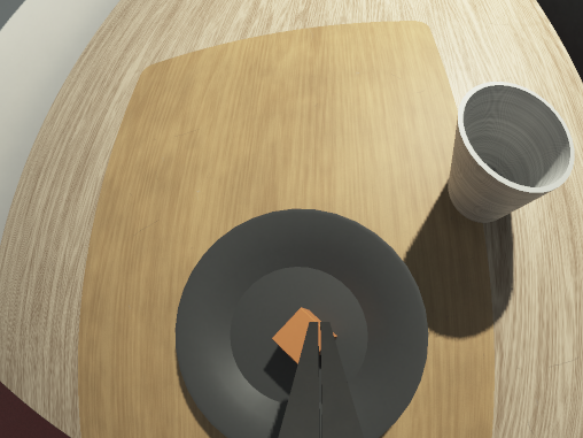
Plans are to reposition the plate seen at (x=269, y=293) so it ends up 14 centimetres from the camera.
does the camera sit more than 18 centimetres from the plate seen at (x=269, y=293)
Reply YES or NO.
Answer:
YES
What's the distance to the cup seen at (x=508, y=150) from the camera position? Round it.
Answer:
roughly 18 centimetres
